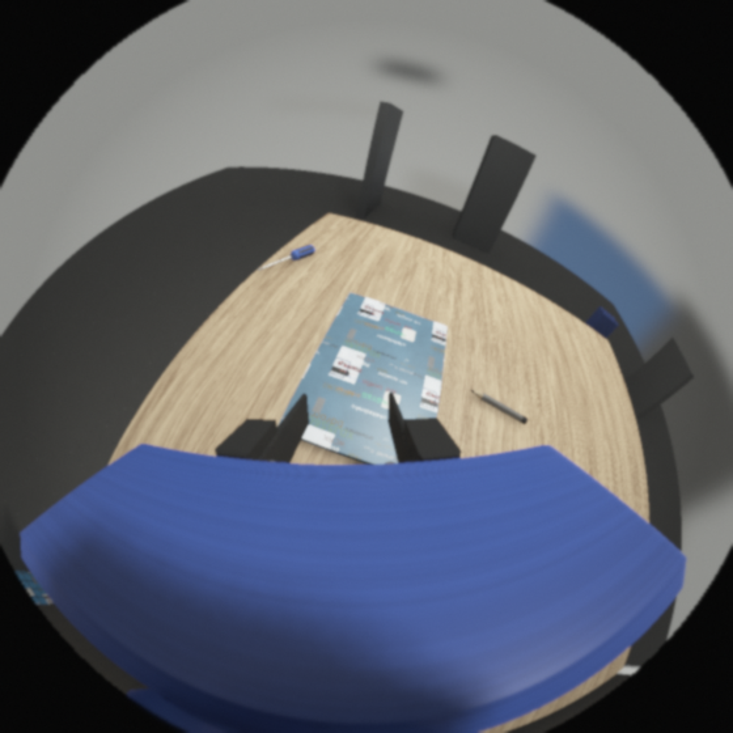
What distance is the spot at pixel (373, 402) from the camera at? approximately 0.278 m
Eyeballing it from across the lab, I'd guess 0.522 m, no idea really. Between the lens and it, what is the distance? approximately 0.278 m
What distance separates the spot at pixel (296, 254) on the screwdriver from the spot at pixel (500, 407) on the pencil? approximately 0.41 m
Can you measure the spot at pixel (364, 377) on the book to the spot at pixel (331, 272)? approximately 0.222 m
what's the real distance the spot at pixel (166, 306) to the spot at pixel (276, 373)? approximately 1.675 m
